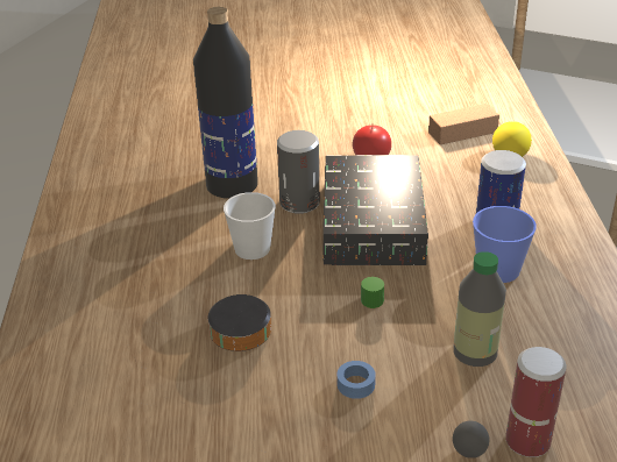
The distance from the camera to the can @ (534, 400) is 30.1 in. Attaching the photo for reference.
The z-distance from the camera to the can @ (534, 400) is 30.1 in.
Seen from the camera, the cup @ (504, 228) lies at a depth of 40.2 in.
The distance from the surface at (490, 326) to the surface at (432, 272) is 6.3 in.
